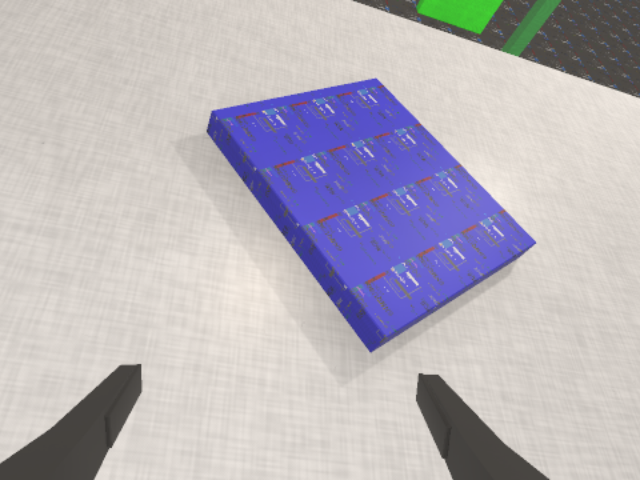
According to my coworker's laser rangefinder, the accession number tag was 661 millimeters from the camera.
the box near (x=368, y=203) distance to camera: 365 millimeters
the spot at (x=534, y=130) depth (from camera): 567 millimeters
